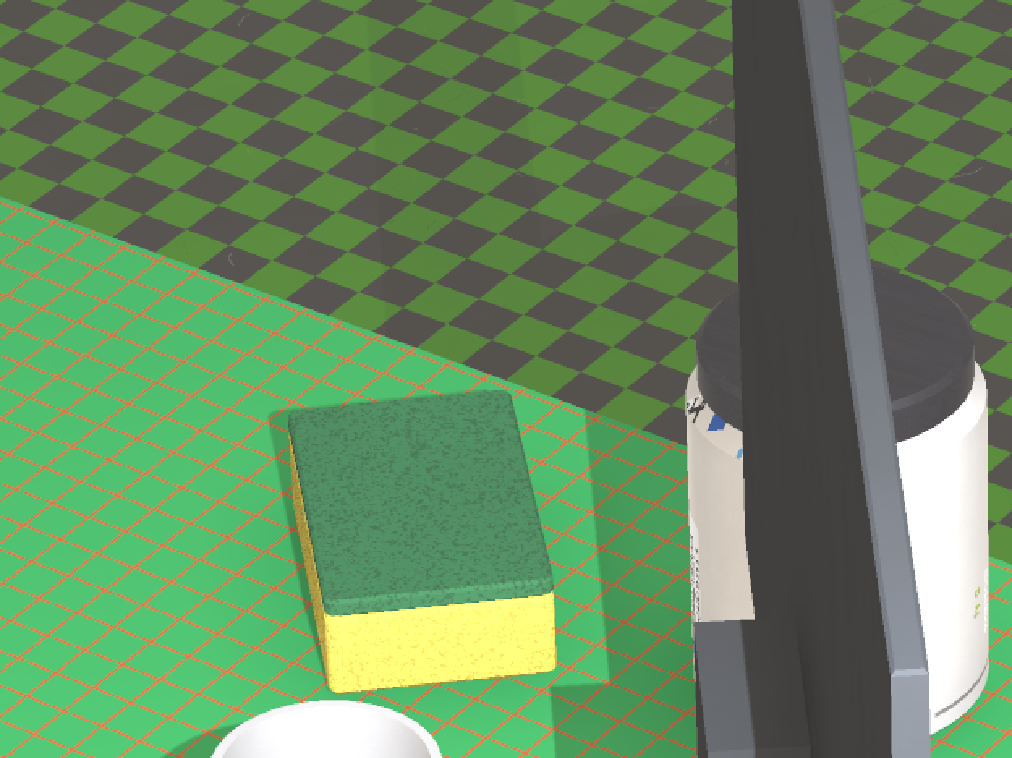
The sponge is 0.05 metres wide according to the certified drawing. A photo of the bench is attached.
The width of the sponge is 0.05 metres.
